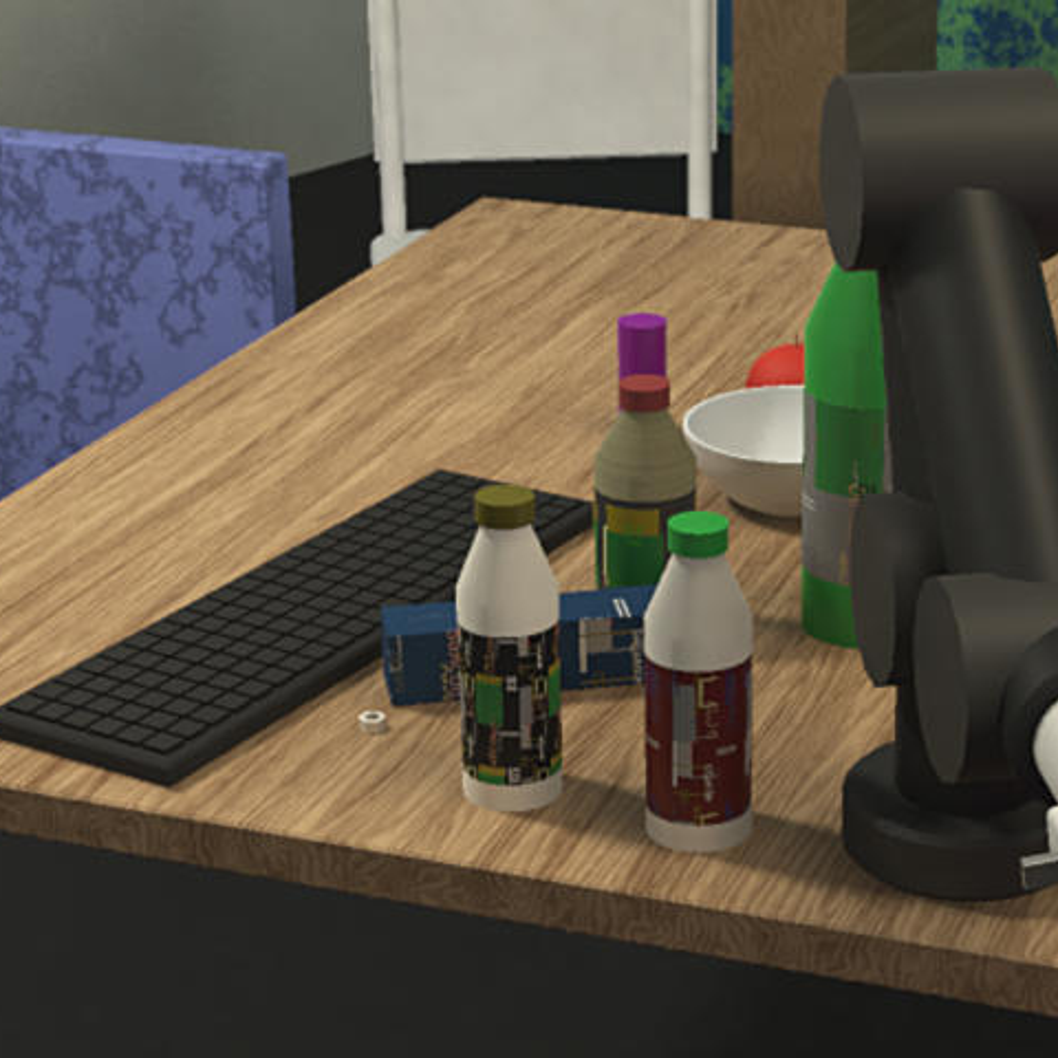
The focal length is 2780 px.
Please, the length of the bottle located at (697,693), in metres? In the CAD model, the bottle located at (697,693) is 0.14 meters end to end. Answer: 0.14 meters.
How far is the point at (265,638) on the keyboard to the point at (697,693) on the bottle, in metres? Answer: It comes to 0.28 meters.
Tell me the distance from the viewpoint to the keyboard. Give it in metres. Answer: The camera is 1.28 meters from the keyboard.
